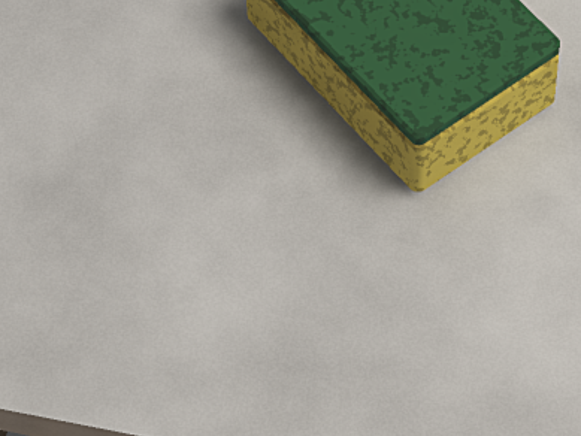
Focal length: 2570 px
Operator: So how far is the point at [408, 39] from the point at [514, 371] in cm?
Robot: About 11.1 cm.
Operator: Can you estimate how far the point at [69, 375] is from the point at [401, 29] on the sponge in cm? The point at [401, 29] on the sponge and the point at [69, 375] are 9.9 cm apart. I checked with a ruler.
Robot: From what you told me, 9.9 cm.
